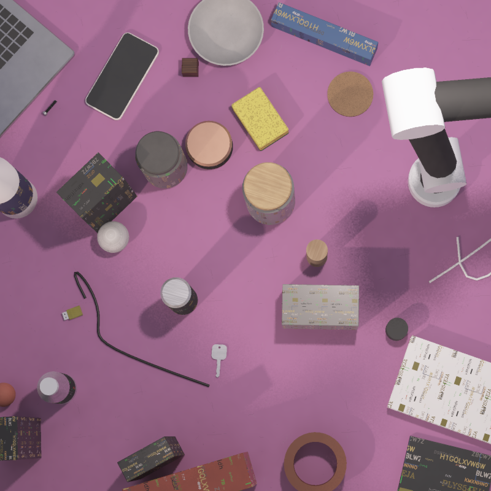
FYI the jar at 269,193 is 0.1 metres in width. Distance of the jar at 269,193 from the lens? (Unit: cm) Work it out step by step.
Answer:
Physical size ~ 10.0 cm (from the question)
Edge pixels: (245, 201), (293, 186)
Size in pixels = sqrt((293 - 245)**2 + (201 - 186)**2) = 50 px
Focal length ~ 1320 px
Depth = focal length * physical size / size in pixels = 1320 * 10.0 / 50 = 264.0 cm
